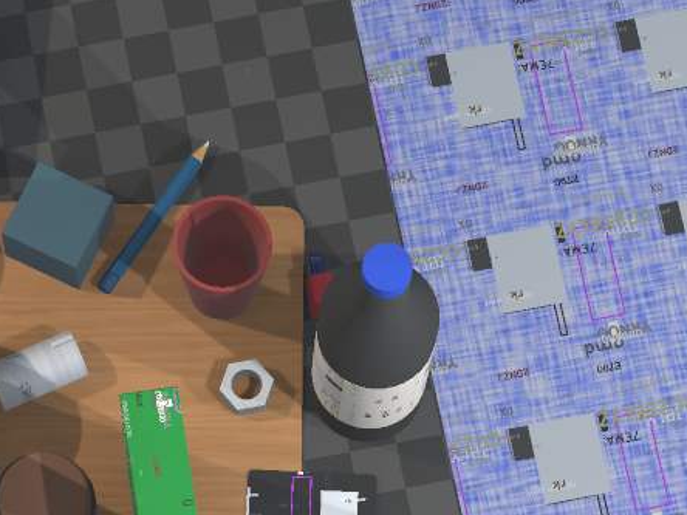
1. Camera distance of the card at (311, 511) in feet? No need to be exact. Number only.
8
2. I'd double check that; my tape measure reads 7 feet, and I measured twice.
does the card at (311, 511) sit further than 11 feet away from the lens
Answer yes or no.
no
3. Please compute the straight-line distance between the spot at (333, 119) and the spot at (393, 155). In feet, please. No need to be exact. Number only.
2
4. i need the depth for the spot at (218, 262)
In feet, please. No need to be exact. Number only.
7
